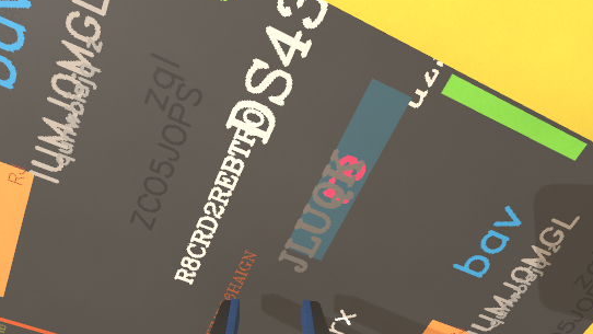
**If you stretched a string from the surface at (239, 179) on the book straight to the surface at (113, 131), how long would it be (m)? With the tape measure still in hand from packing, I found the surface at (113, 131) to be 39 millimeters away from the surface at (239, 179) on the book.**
0.039m

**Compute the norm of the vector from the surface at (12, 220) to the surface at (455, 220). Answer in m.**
0.143m

